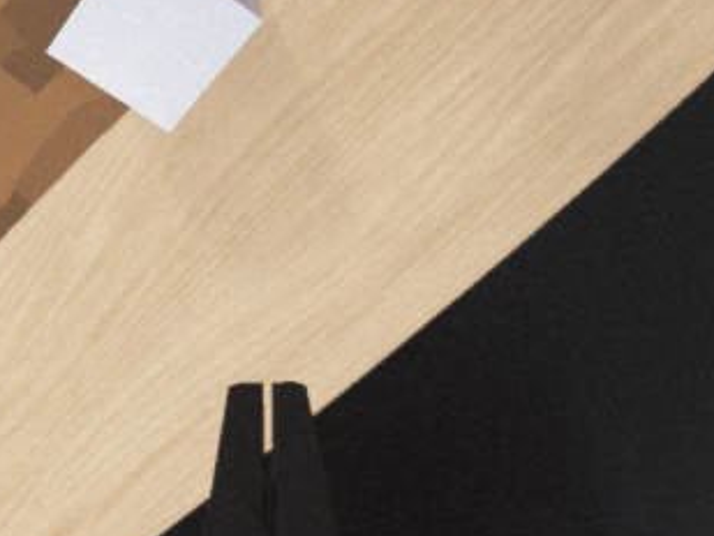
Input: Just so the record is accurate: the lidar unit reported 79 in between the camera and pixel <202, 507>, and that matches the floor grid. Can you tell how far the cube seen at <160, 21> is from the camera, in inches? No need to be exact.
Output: 9
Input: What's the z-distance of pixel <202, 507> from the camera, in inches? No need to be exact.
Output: 79
